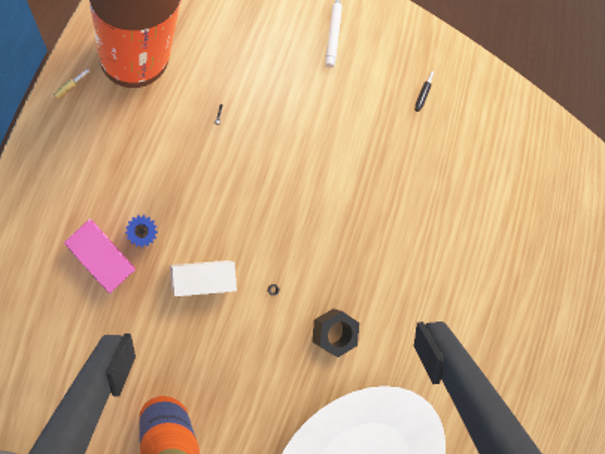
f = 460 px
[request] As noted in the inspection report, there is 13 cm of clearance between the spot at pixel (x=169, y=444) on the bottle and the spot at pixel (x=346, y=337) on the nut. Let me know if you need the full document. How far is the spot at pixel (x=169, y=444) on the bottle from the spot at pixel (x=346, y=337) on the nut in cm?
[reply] 13 cm
